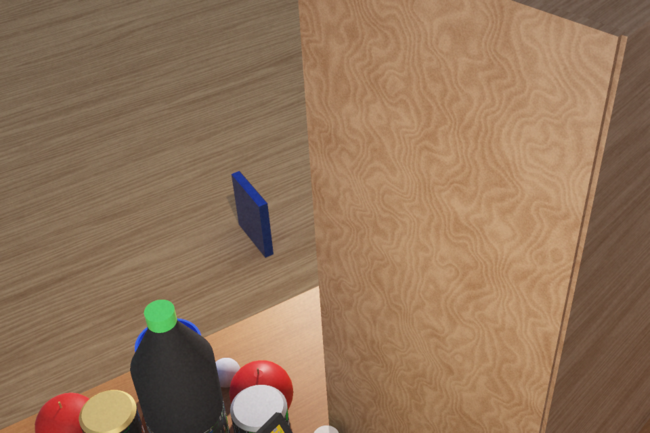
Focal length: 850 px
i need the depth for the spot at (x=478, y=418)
Around 78.2 cm.
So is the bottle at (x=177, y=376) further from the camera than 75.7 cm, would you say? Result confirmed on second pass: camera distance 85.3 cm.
Yes.
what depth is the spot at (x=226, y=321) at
Around 251.9 cm.
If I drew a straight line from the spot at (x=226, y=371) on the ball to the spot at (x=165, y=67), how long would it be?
Around 272.7 cm.
